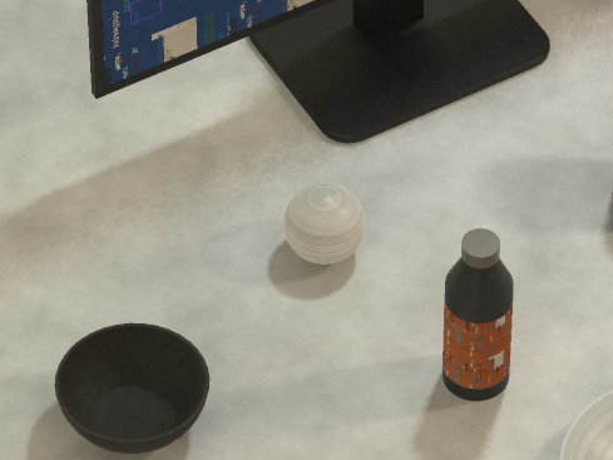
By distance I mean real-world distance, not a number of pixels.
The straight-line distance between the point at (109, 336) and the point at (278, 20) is 0.33 m.
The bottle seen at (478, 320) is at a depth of 3.61 m.
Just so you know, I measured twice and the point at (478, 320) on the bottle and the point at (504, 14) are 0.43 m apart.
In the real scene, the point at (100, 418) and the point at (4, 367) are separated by 0.1 m, point to point.
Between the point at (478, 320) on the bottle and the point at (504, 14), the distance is 0.43 m.
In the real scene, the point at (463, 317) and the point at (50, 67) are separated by 0.51 m, point to point.
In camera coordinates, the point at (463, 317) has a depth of 3.63 m.
